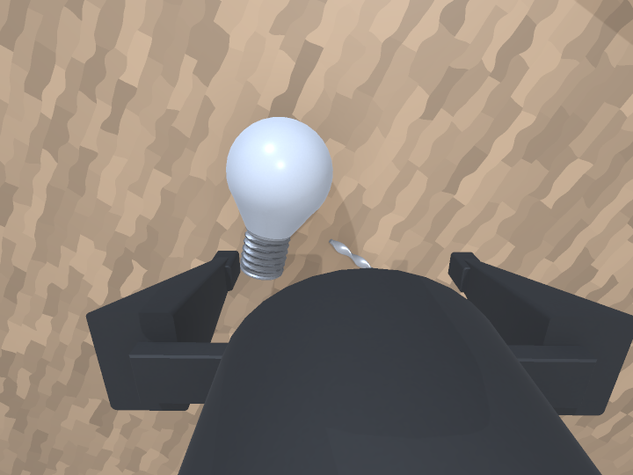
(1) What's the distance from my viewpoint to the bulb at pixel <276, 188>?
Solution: 165 millimeters.
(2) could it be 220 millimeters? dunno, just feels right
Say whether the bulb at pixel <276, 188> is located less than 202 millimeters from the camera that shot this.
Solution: Yes.
